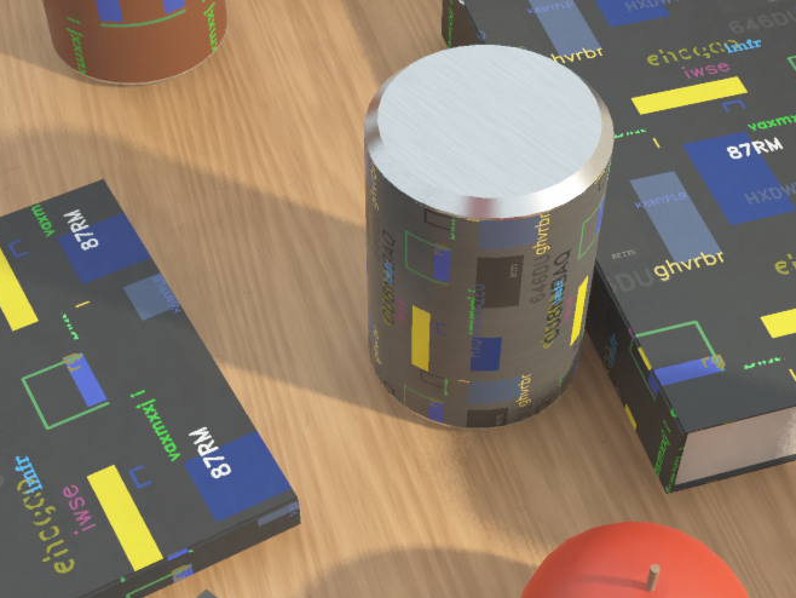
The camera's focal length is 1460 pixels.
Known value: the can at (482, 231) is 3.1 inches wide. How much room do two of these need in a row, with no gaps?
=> Going by the figure you gave, it's 6.2 inches.
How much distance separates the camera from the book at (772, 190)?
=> The depth is 22.8 inches.
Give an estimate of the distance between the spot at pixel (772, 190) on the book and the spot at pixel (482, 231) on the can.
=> It comes to 6.7 inches.
